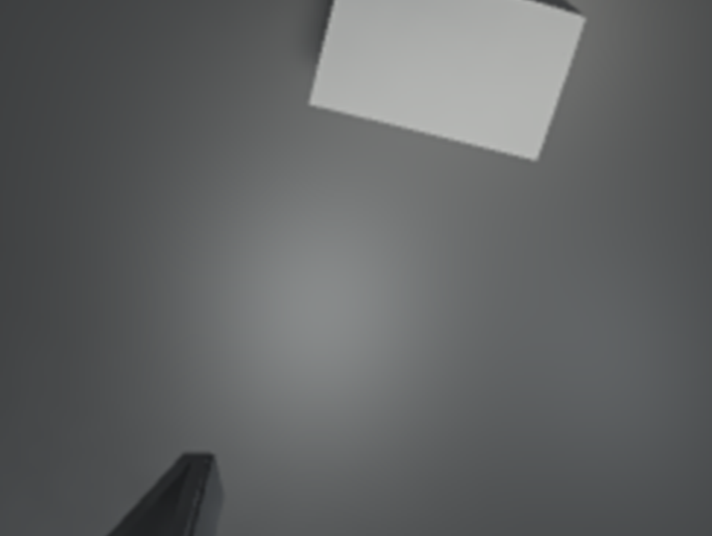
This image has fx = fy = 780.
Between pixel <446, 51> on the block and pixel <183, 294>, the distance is 0.19 meters.
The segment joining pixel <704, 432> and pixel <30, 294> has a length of 0.392 meters.
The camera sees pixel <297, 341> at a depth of 0.402 meters.
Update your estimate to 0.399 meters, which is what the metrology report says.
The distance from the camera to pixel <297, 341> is 0.399 meters.
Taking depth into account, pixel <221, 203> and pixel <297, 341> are 0.084 meters apart.
